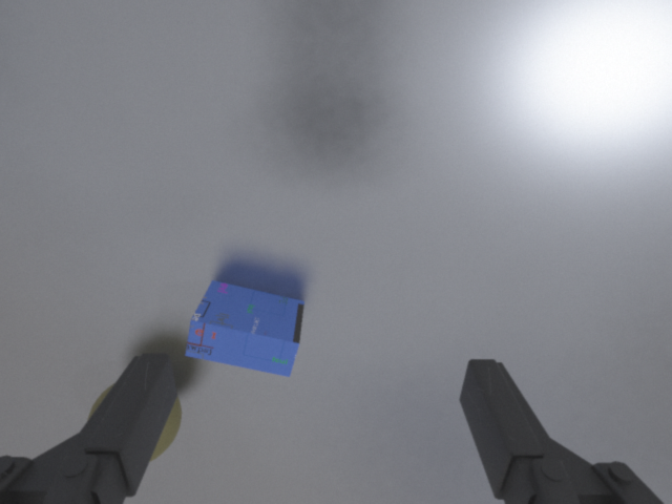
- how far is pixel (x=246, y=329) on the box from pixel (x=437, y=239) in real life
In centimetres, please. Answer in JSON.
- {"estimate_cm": 14.5}
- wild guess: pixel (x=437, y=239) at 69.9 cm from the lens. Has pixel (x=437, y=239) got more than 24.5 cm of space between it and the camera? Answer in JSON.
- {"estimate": true}
